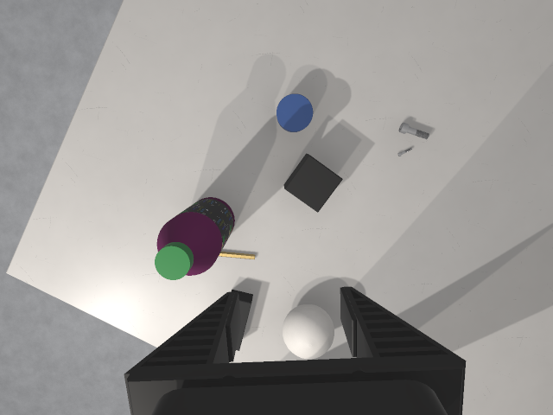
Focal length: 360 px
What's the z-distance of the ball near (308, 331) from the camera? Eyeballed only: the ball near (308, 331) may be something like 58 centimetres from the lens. 42.6 centimetres
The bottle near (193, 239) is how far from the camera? 32.5 centimetres
